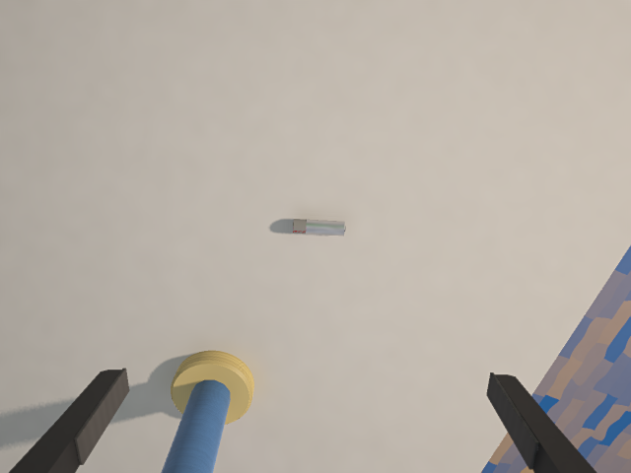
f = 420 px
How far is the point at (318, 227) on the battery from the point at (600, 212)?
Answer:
roughly 11 in
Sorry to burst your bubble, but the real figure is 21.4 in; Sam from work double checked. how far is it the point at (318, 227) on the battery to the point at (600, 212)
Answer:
21.4 in, as you mentioned.
